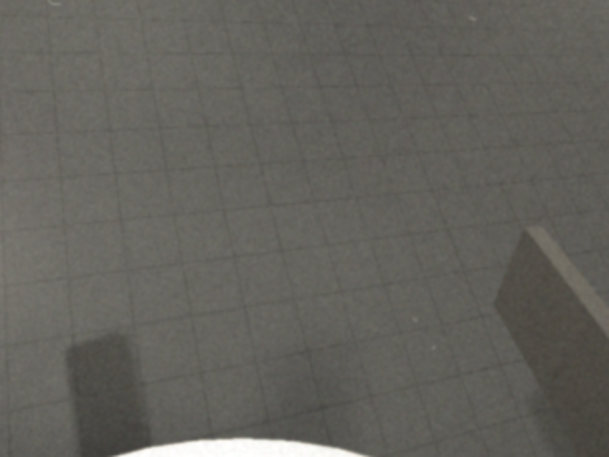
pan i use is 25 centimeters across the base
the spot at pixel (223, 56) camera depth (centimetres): 18
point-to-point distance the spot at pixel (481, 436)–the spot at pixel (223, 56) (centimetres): 15
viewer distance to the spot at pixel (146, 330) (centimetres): 13
